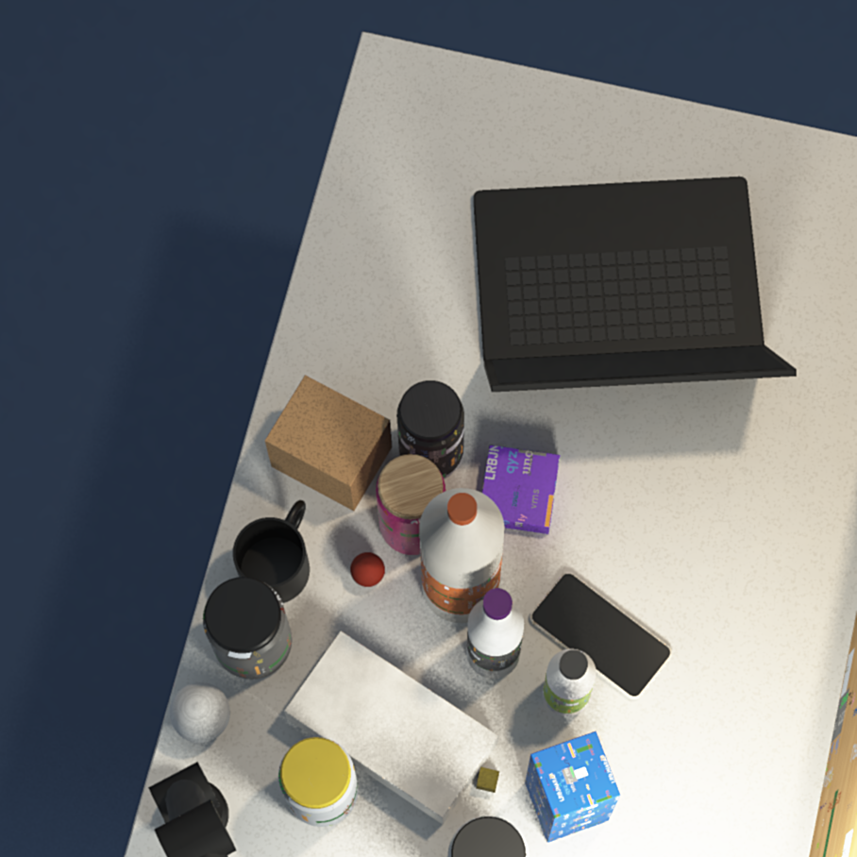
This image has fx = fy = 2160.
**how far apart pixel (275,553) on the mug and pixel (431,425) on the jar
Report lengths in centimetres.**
25

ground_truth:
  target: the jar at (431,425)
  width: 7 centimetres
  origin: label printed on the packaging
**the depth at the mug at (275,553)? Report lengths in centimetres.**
237

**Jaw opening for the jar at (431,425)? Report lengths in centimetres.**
7

